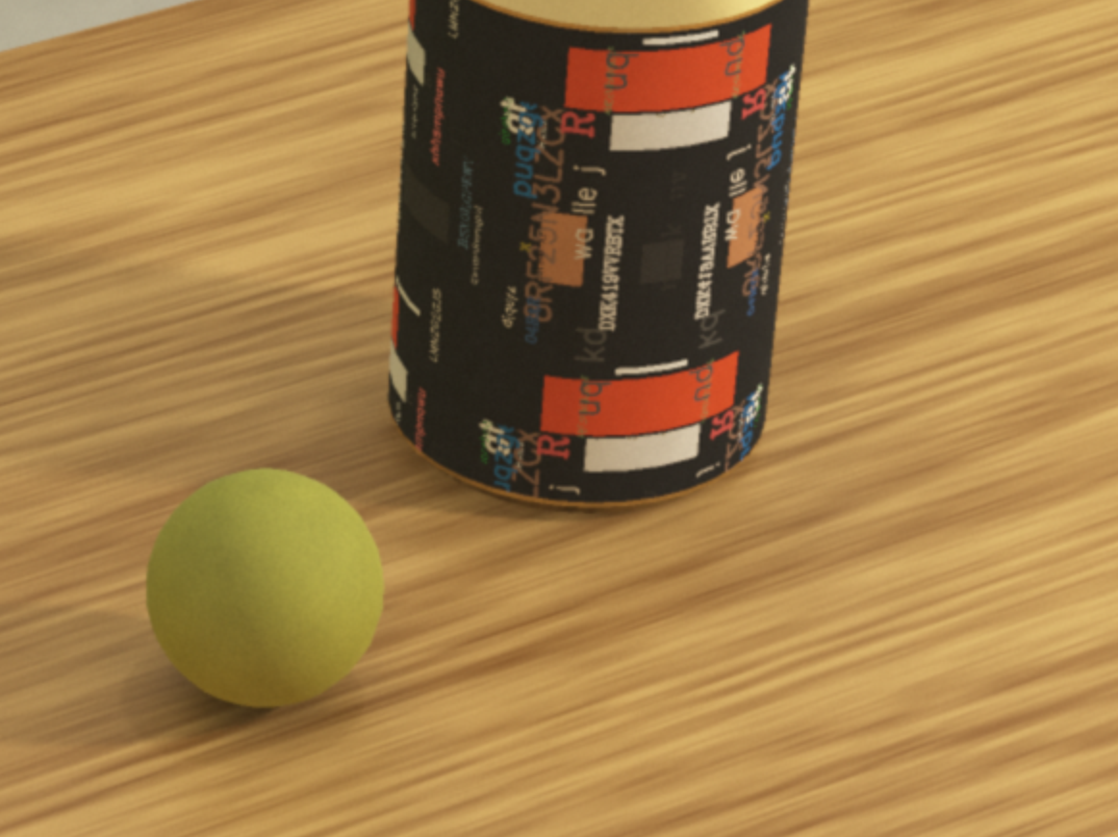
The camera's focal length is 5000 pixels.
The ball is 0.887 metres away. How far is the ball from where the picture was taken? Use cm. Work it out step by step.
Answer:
Distance ≈ 88.7 cm (from the question)
Answer: 88.7 cm
